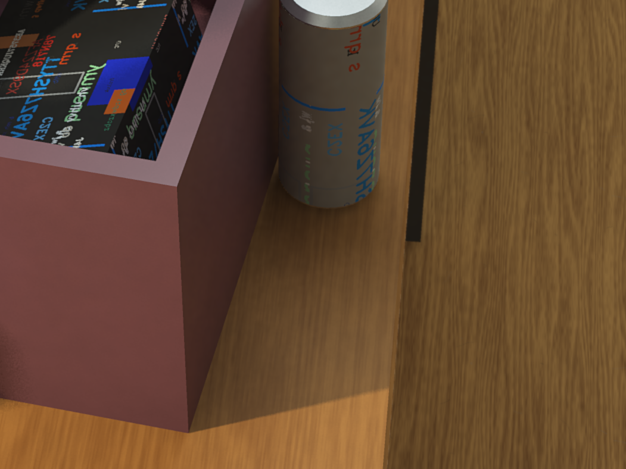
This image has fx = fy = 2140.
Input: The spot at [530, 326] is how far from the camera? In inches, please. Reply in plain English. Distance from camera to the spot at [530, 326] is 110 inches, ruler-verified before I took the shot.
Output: Along the camera's viewing axis, the spot at [530, 326] is 110 inches out.
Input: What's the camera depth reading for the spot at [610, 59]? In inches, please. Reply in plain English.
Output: The z-distance from the camera to the spot at [610, 59] is 123.7 inches.
